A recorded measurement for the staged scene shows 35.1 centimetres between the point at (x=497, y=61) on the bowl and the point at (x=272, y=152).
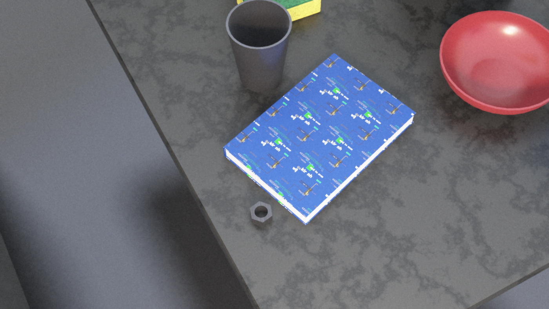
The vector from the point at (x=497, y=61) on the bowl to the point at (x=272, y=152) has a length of 35.1 centimetres.
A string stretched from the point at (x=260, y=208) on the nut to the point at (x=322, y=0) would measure 36 centimetres.
